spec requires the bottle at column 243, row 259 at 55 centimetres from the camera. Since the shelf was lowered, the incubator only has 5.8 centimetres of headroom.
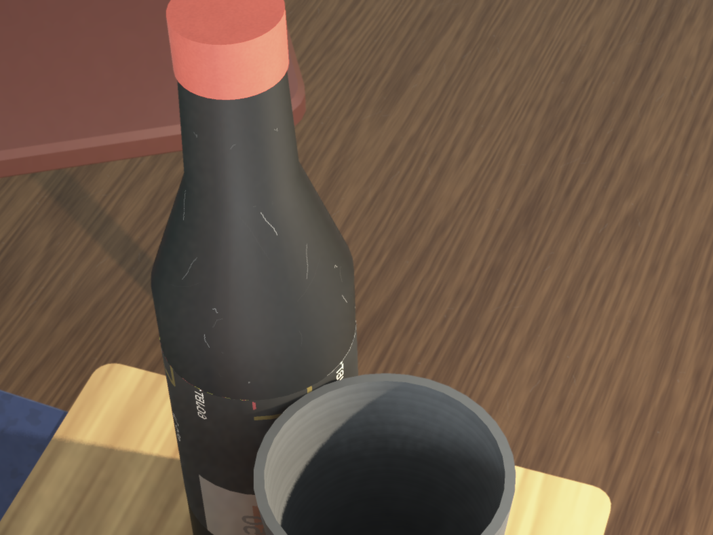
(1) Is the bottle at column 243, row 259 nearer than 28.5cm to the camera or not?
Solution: no
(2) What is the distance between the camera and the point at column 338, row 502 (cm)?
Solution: Around 47.7cm.
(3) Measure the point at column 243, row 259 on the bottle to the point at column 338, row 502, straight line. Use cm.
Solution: Around 10cm, point to point.
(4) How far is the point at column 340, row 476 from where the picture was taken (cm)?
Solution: 47.1cm, roughly.
